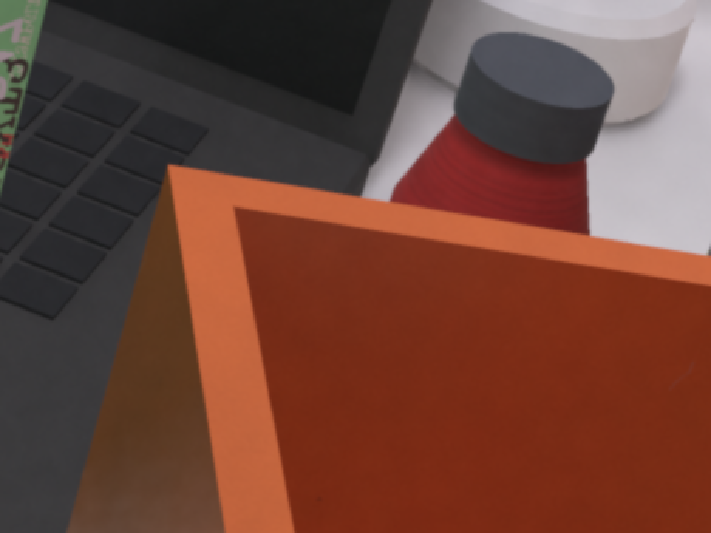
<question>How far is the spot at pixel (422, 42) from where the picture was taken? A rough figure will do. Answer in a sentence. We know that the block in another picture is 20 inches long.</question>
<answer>The z-distance from the camera to the spot at pixel (422, 42) is 35 inches.</answer>
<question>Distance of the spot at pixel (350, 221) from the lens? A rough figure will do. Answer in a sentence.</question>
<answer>Relative to the camera, the spot at pixel (350, 221) sits at a depth of 18 inches.</answer>
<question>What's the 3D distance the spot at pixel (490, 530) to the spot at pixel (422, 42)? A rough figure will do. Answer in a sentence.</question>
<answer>The vector from the spot at pixel (490, 530) to the spot at pixel (422, 42) has a length of 16 inches.</answer>
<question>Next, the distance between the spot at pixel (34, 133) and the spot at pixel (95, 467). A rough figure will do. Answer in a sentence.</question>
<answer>The straight-line distance between the spot at pixel (34, 133) and the spot at pixel (95, 467) is 12 inches.</answer>
